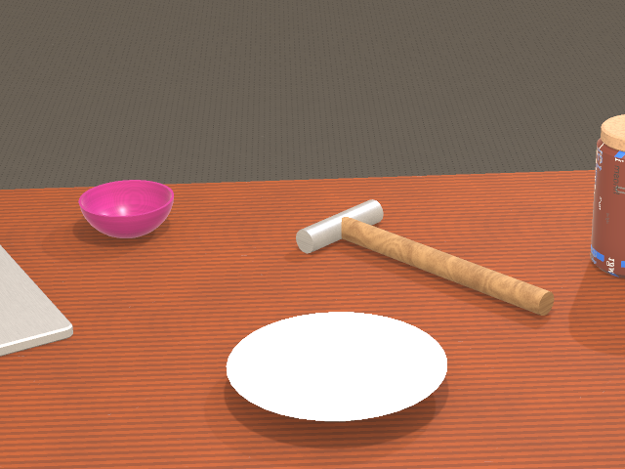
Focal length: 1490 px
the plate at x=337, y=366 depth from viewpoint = 1.36 m.
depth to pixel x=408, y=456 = 1.23 m.
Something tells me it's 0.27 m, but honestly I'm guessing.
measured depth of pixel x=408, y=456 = 1.23 m.
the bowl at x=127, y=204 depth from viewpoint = 1.7 m.
